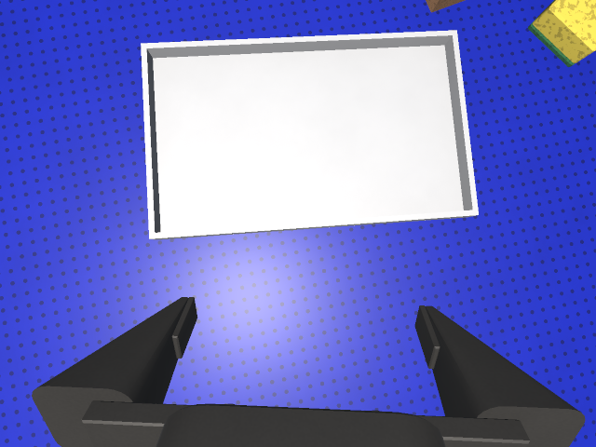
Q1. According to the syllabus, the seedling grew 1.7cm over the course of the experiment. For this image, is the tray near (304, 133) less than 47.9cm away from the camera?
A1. yep

